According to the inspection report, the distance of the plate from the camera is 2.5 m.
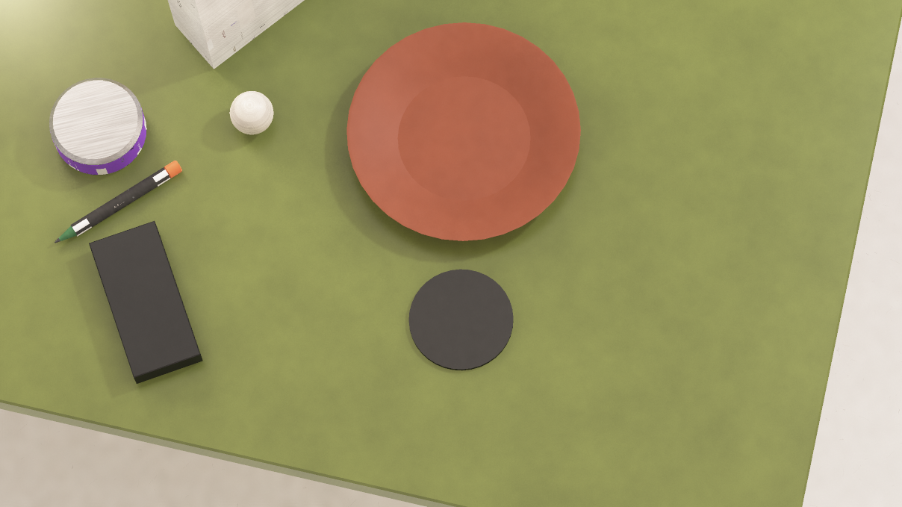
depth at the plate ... 2.5 m
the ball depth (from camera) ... 2.47 m
